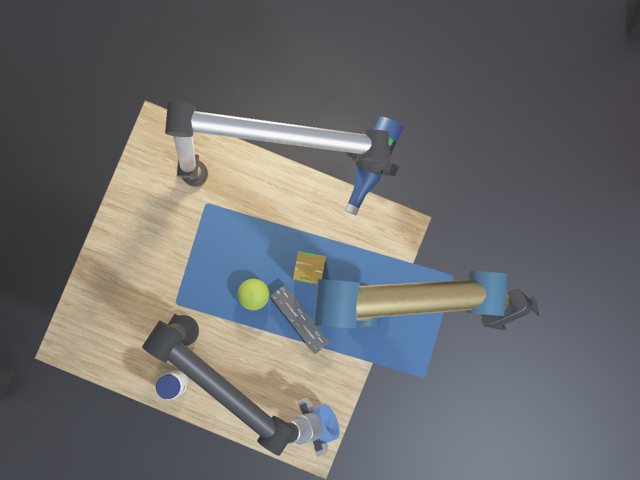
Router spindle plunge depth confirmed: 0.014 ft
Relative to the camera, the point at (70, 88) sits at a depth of 11.4 ft.
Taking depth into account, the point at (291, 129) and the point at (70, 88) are 5.8 ft apart.
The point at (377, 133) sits 6.6 ft from the camera.
